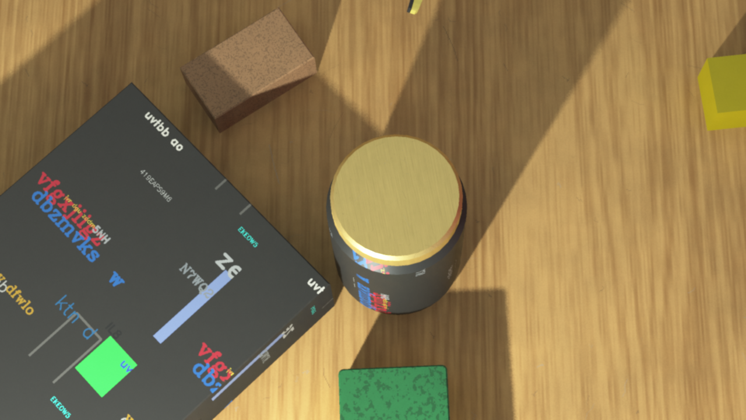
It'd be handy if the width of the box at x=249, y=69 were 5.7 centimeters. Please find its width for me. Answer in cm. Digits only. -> 4.9
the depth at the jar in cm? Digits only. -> 78.7
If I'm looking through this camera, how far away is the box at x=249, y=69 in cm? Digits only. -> 92.3
